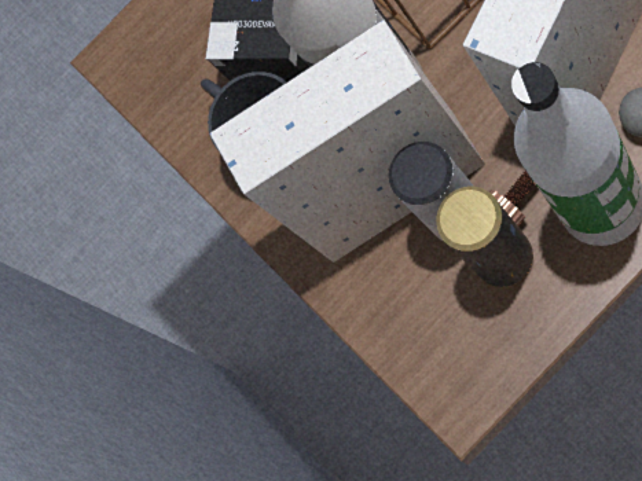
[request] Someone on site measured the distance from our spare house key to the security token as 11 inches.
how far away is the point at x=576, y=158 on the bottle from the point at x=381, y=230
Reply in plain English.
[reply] Around 11.5 inches.
